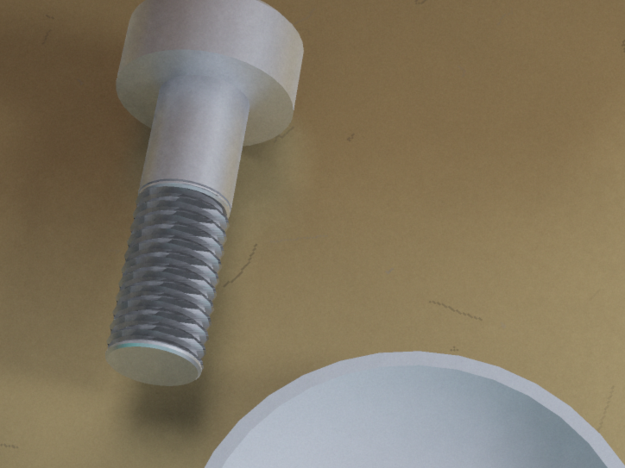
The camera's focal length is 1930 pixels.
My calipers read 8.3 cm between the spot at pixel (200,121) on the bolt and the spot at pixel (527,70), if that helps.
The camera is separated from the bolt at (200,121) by 39.5 cm.
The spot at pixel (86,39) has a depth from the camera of 43.8 cm.
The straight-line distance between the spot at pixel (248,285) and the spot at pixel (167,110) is 4.1 cm.
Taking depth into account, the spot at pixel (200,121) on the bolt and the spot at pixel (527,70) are 8.3 cm apart.
